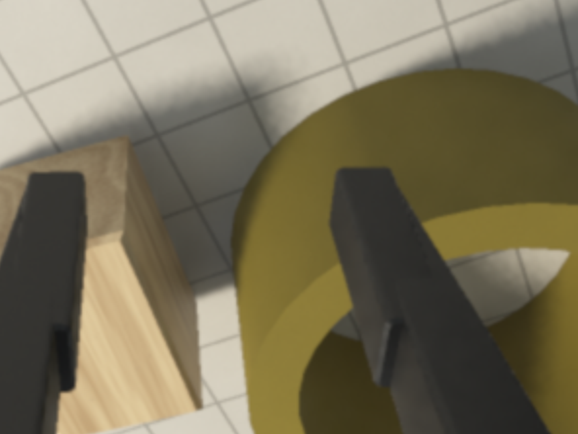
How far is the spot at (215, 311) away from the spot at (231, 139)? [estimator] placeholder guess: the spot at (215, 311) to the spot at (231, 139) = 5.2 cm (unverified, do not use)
~5.5 cm.
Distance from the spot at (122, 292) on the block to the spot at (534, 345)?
~11.3 cm.
